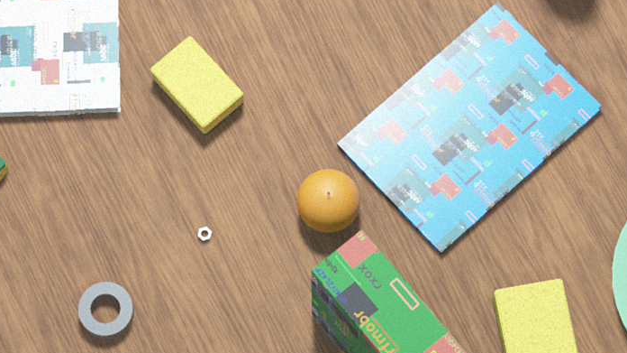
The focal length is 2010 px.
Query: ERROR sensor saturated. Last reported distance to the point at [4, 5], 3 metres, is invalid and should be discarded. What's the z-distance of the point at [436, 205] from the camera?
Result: Approximately 2.15 metres.
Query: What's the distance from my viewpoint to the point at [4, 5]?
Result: Approximately 2.21 metres.
